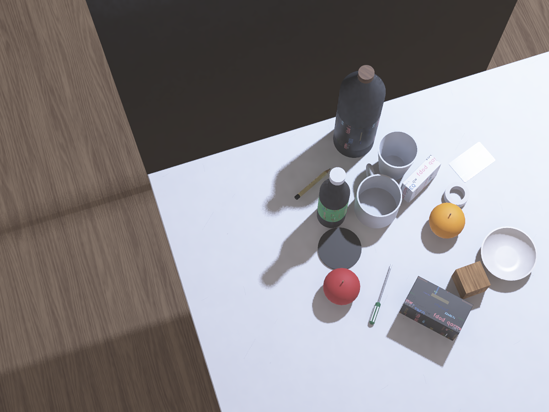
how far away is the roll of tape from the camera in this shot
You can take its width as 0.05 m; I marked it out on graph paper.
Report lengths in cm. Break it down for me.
Real size ~ 5.0 cm (from the question)
Endpoints: (445, 189), (468, 197)
Apparent size = sqrt((468 - 445)**2 + (197 - 189)**2) = 24 px
Focal length ~ 970 px
Distance = focal length * real size / apparent size = 970 * 5.0 / 24 = 202.1 cm
